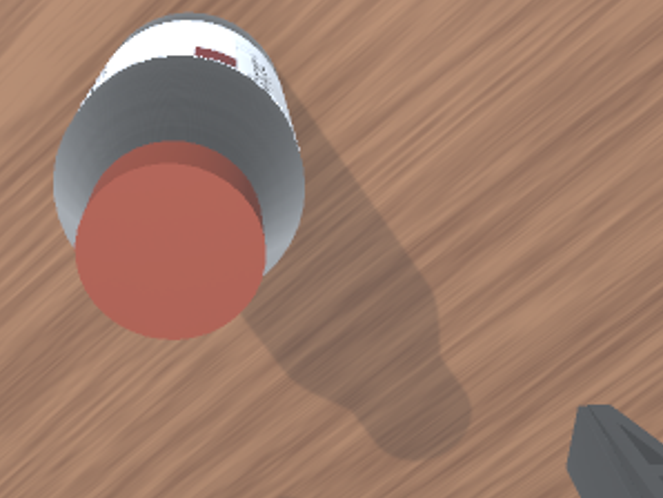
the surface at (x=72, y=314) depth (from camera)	0.256 meters.
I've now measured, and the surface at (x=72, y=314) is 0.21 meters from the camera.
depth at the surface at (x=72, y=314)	0.21 meters.
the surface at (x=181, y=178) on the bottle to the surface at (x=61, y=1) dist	0.091 meters.
